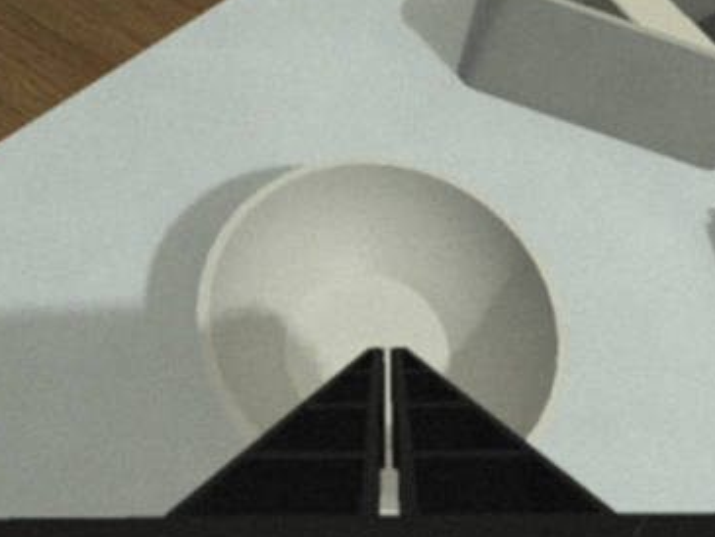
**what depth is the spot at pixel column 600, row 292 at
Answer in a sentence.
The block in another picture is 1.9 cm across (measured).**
I'd estimate 22.2 cm.

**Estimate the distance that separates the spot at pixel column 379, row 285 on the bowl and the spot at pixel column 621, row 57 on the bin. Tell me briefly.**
About 14.8 cm.

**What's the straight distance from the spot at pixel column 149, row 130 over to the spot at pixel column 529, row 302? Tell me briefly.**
Roughly 15.8 cm in a straight line.

